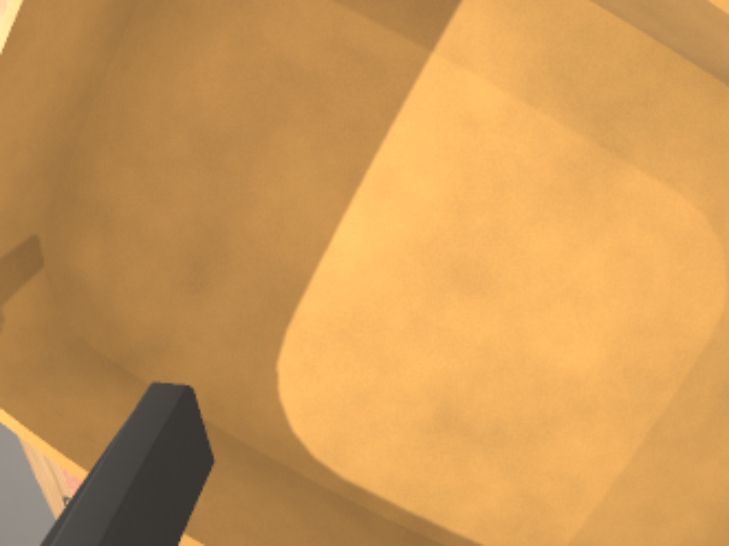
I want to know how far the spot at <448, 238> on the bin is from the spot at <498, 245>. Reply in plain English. Straight-line distance, the spot at <448, 238> on the bin to the spot at <498, 245>: 17 mm.
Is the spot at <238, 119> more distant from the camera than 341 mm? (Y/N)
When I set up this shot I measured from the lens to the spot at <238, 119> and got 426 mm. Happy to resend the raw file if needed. Y
